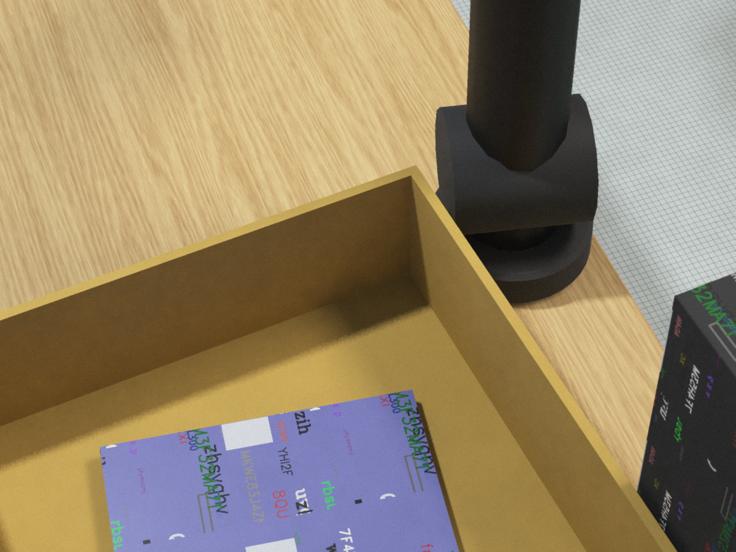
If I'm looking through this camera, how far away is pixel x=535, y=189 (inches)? Approximately 51.3 inches.
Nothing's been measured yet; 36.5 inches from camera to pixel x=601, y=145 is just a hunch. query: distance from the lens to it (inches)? Approximately 91.7 inches.
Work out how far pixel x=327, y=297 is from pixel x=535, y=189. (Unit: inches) Approximately 7.5 inches.
